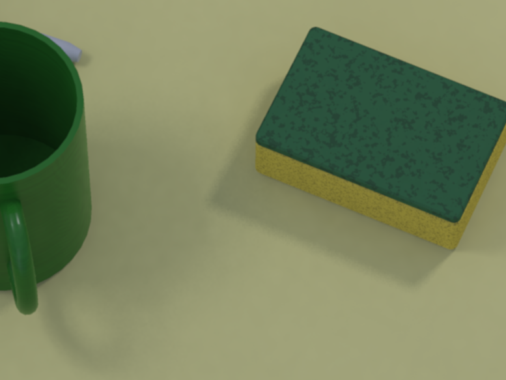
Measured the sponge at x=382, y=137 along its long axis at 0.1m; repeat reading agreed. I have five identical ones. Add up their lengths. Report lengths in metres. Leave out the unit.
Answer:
0.5
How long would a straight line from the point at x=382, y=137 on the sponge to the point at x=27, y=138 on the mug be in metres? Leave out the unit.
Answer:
0.16
